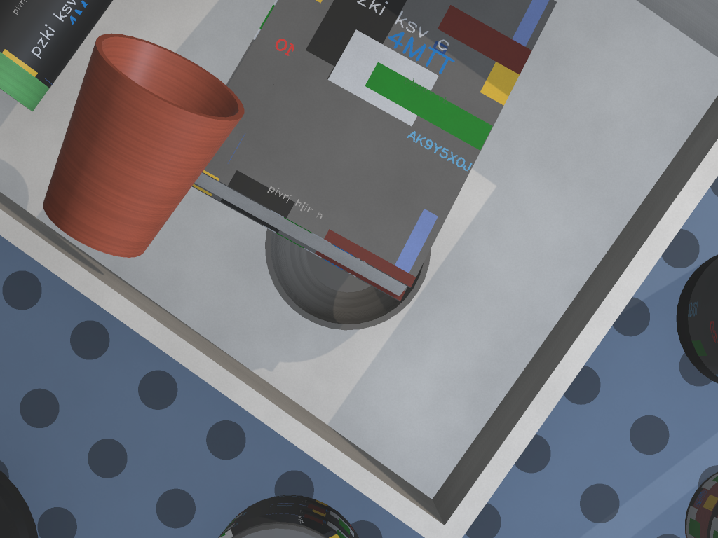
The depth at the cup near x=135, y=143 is 939 mm.
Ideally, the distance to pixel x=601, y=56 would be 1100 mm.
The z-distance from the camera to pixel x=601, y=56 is 1106 mm.
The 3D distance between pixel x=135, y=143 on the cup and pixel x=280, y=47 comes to 126 mm.
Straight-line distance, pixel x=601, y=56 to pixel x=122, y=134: 295 mm.
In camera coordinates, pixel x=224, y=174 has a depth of 1003 mm.
